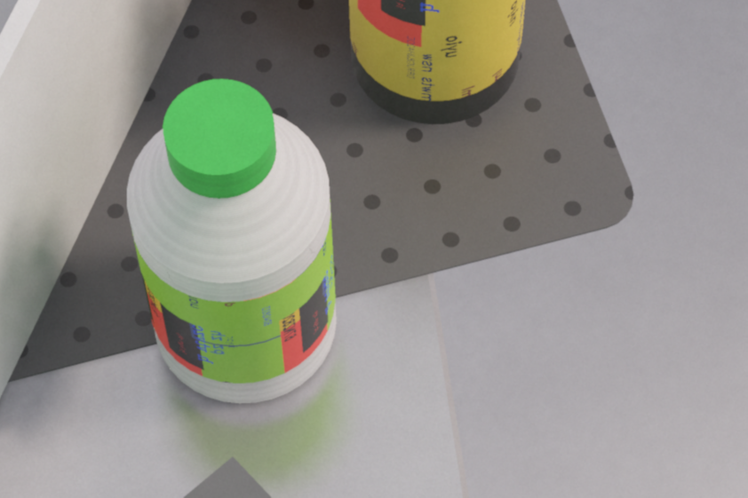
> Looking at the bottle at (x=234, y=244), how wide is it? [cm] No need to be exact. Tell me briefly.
Edge to edge, the bottle at (x=234, y=244) spans 6 cm.
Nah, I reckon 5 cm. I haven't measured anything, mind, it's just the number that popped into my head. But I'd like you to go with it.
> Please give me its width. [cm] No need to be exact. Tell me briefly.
The physical width of the bottle at (x=234, y=244) comes out to 6 cm.
